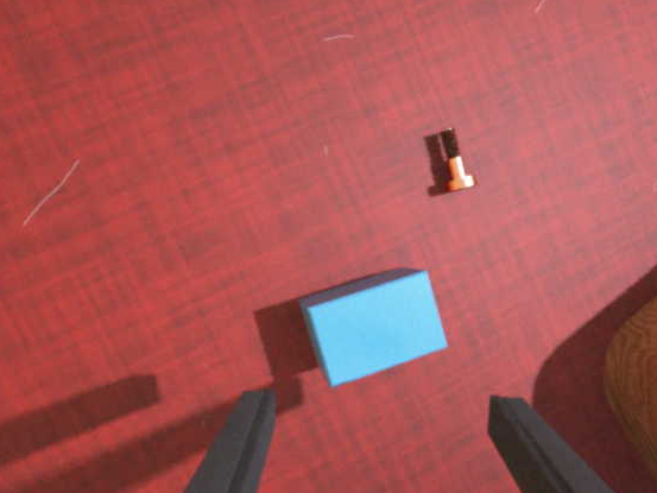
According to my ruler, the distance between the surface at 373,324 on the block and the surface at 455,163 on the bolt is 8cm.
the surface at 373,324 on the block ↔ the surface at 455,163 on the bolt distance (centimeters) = 8
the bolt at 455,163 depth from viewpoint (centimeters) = 19
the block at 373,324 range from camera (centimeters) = 16
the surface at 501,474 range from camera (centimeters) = 21
